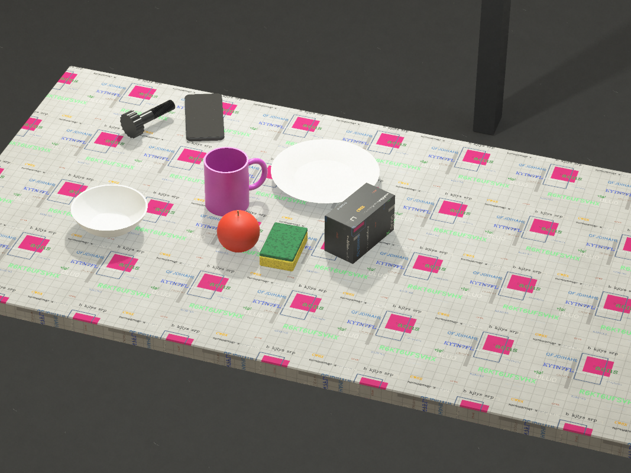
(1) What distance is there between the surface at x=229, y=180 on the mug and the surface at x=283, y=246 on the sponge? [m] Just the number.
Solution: 0.16
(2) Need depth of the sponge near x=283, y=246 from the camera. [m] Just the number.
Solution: 3.27
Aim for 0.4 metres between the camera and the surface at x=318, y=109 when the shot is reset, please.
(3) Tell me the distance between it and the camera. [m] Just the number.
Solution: 5.25
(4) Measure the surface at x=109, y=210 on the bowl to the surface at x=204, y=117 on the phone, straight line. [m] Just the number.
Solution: 0.32
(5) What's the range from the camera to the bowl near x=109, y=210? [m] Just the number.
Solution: 3.38
